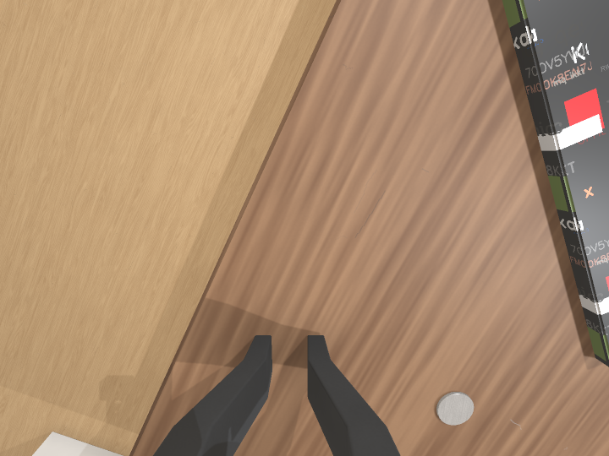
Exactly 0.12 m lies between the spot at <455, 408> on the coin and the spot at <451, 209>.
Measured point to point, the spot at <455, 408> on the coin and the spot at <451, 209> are 0.12 m apart.
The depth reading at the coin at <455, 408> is 0.2 m.
